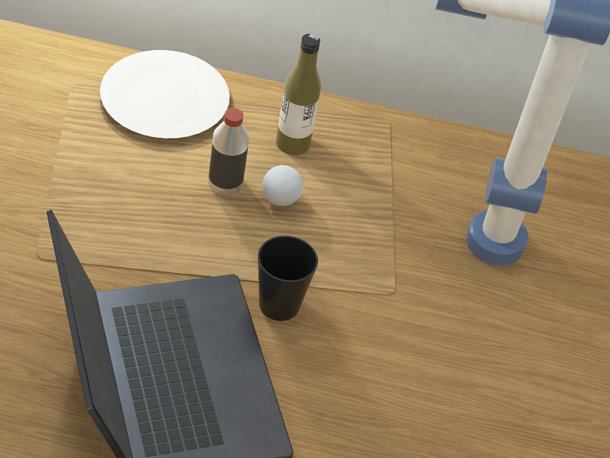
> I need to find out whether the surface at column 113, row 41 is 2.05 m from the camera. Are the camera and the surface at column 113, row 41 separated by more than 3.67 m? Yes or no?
no
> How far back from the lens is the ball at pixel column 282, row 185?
about 2.14 m
